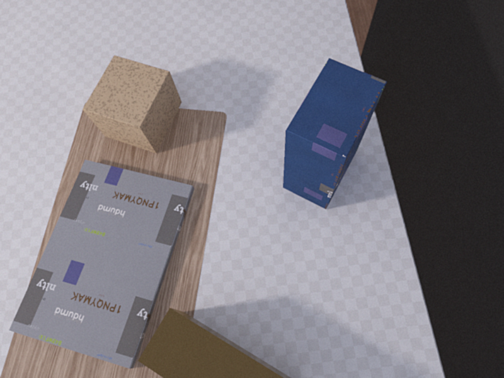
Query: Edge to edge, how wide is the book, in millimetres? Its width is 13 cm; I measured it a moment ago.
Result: 130
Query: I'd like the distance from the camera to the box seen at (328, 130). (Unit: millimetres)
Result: 316
